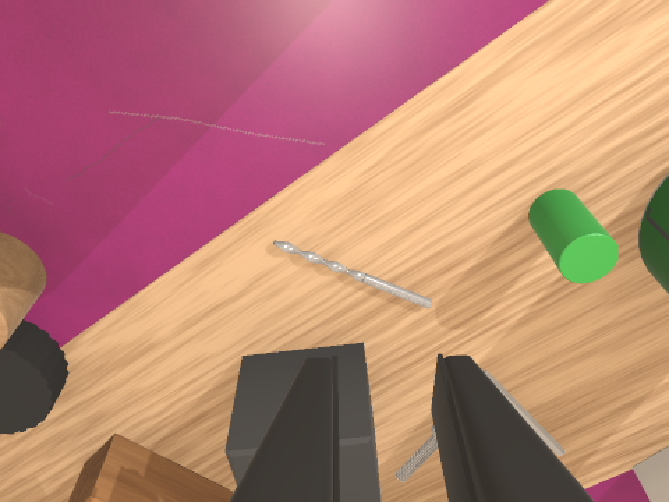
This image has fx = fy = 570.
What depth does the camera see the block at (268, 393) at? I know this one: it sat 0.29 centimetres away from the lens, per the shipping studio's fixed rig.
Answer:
It looks closer to 21 centimetres, so I'd double-check that 0.29 centimetres.
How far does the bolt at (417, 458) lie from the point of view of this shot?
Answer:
25.6 centimetres
